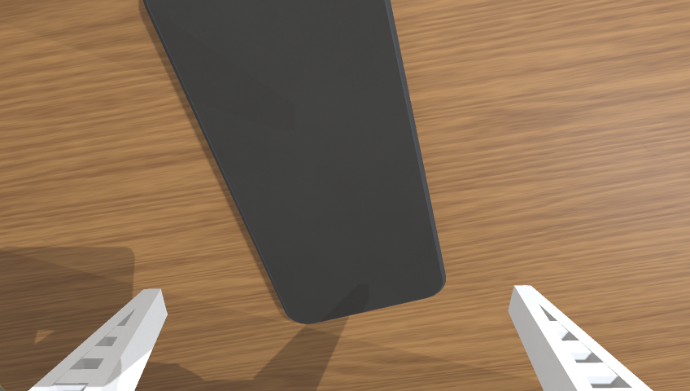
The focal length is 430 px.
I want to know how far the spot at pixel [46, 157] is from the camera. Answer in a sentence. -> It's roughly 0.171 metres from the lens.
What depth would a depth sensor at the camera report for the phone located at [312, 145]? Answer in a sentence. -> The phone located at [312, 145] sits about 0.163 metres away.
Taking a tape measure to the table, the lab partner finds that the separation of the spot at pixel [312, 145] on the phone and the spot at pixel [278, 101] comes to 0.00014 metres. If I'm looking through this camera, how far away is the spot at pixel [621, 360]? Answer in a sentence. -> Its depth is about 0.239 metres.
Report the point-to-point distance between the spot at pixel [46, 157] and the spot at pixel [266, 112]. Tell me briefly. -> 0.092 metres
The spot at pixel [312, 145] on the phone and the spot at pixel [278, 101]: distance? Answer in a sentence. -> It looks closer to 0.021 metres, so I'd double-check that 0.00014 metres.
